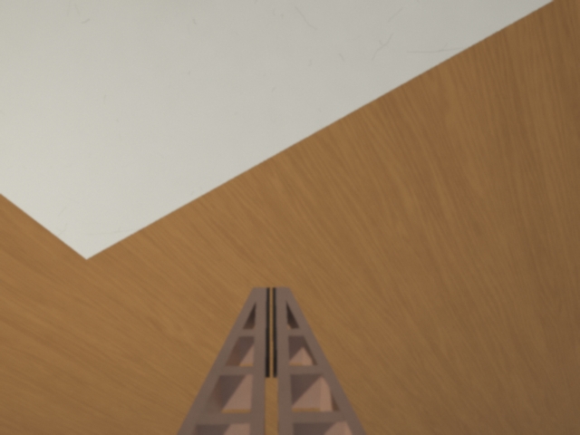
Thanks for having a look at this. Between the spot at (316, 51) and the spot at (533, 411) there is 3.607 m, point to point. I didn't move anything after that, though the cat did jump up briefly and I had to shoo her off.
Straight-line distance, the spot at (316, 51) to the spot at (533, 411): 3.607 m.
